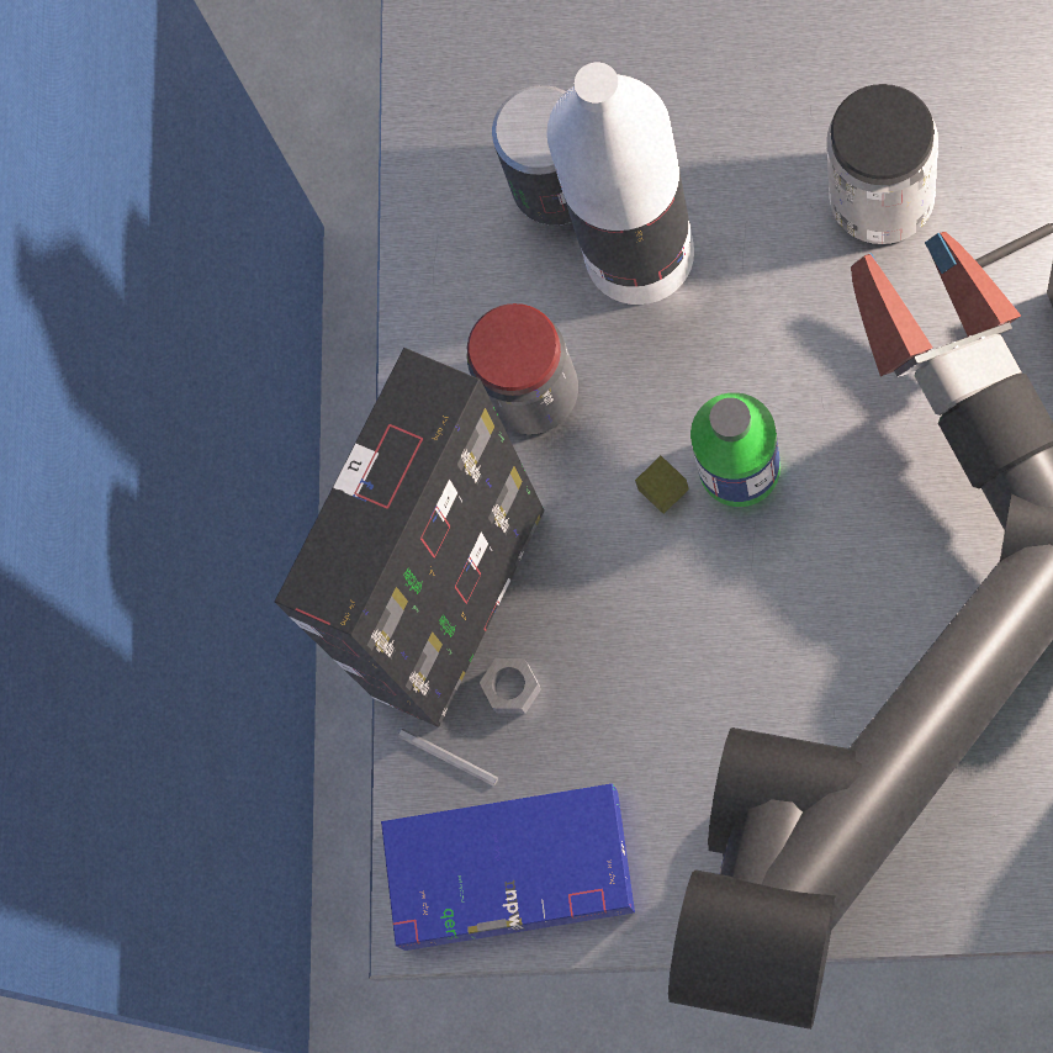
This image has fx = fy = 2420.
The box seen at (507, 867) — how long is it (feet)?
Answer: It comes to about 0.6 feet.
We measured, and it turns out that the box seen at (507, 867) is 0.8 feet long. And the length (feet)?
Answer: It's 0.8 feet long.
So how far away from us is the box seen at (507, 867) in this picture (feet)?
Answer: 8.1 feet.
